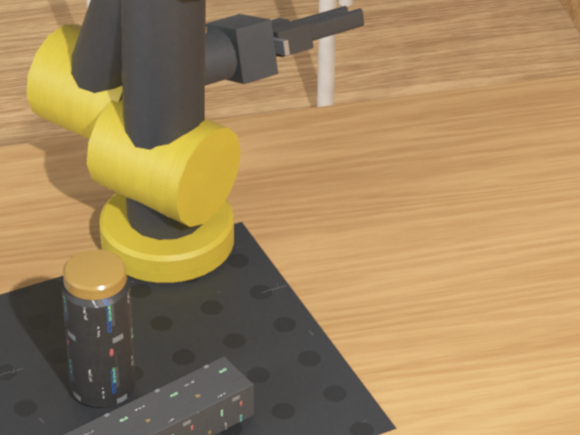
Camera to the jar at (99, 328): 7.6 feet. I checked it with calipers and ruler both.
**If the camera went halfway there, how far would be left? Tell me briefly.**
Going by the figure you gave, it's 3.8 feet.

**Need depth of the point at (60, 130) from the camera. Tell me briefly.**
It's 14.5 feet away.

